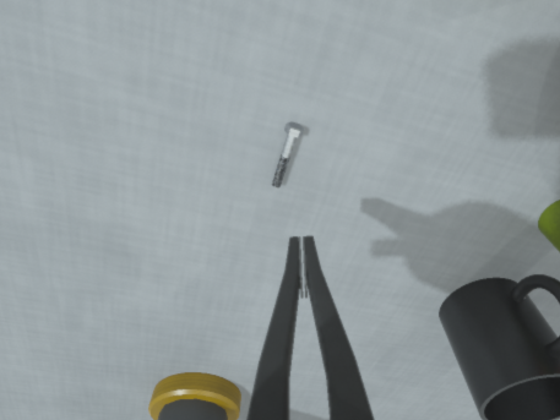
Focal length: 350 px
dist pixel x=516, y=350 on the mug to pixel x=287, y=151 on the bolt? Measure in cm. 19.9
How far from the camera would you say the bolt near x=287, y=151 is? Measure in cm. 20.5
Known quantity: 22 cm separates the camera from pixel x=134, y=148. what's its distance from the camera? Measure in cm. 22
